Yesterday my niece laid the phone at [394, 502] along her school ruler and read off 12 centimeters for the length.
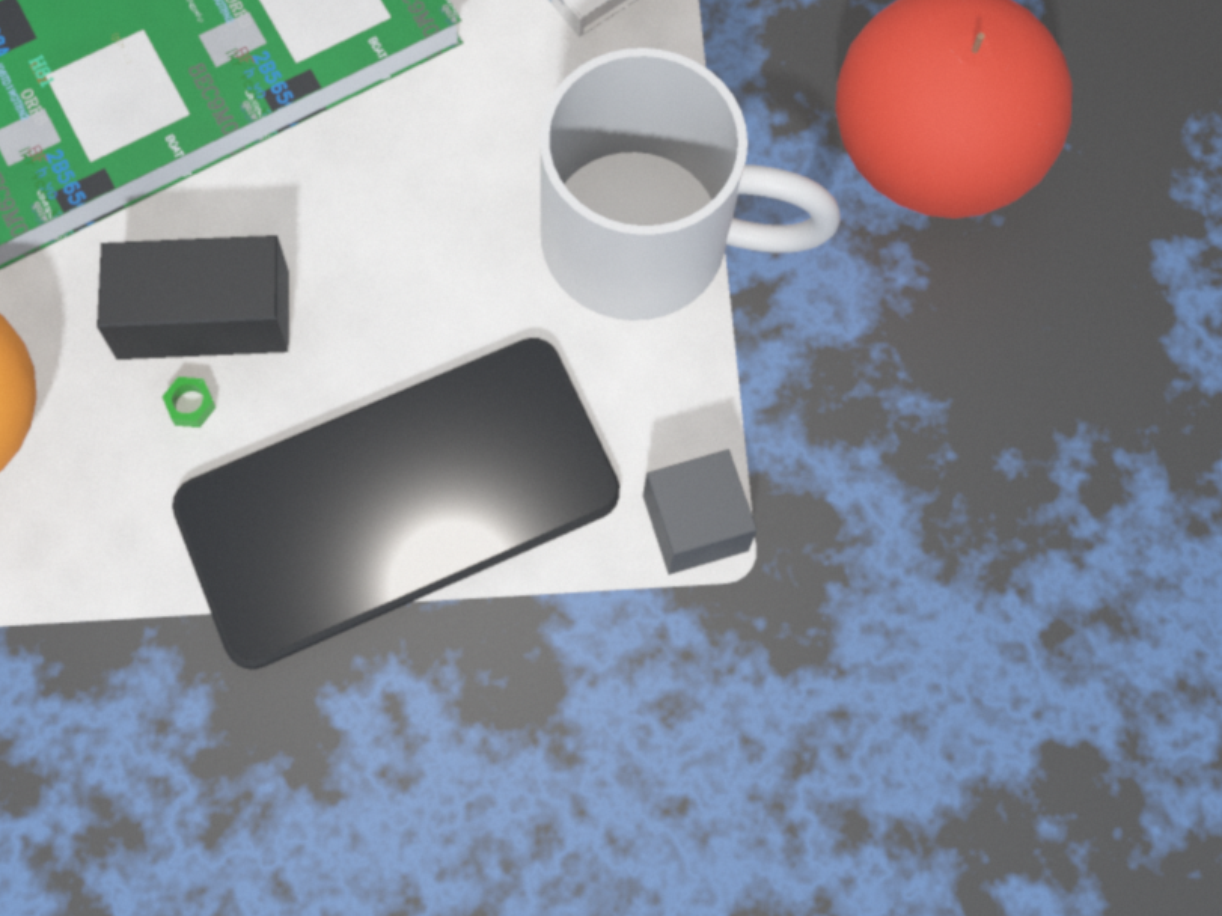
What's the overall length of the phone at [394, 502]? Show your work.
Physical size ≈ 12.0 cm (given)
There's nothing to calculate: the length is 12.0 cm.
